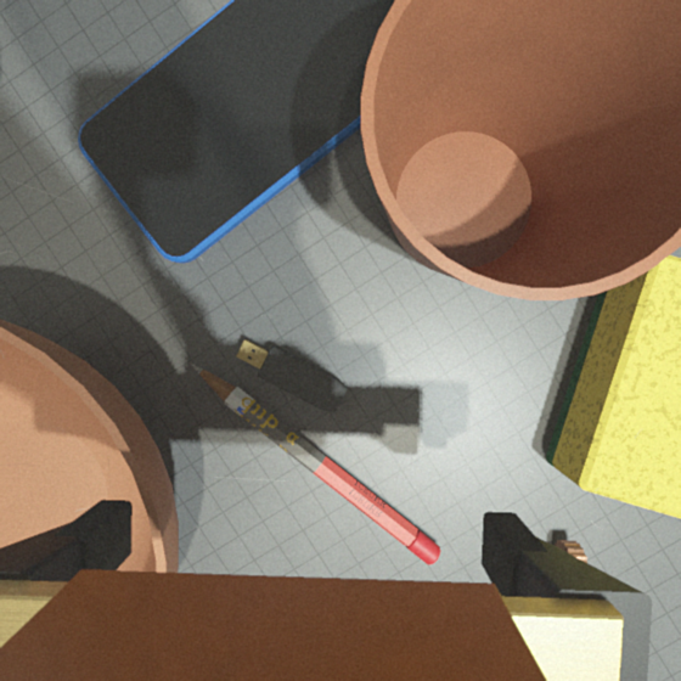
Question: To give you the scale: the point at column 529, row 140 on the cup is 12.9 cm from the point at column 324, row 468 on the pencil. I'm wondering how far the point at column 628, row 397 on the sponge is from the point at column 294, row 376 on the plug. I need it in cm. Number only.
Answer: 10.4

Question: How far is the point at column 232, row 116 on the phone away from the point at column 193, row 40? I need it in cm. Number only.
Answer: 2.8

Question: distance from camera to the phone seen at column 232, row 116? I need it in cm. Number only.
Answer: 15.8

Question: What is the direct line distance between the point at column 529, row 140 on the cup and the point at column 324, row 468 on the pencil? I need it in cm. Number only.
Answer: 12.9

